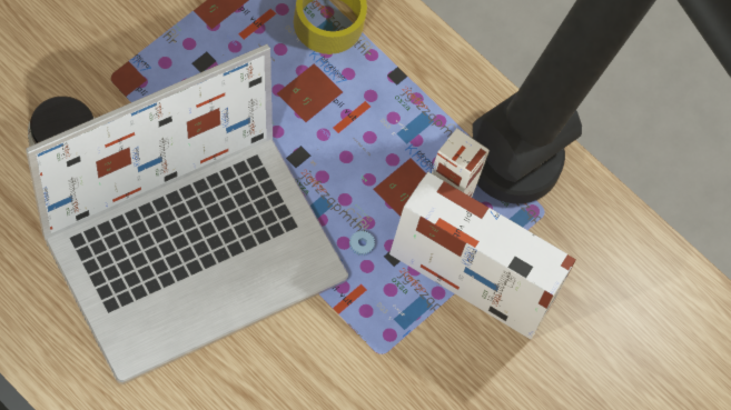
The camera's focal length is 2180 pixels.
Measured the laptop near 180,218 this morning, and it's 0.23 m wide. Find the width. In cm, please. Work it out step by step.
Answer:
Physical span = 23.0 cm (given)
Answer: 23.0 cm
